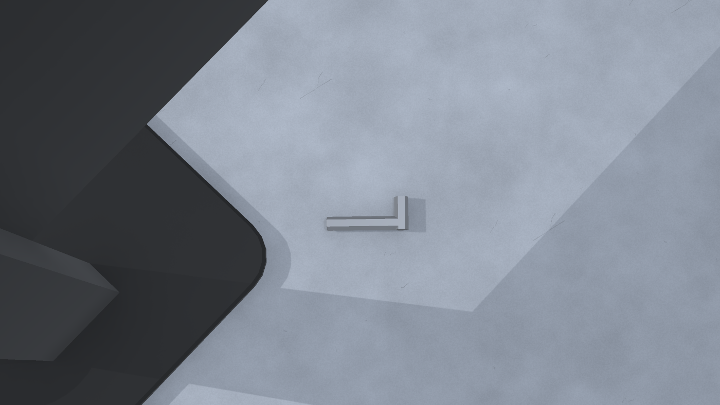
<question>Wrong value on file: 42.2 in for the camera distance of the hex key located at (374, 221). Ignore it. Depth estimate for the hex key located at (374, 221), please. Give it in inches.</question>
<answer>~29.9 in</answer>
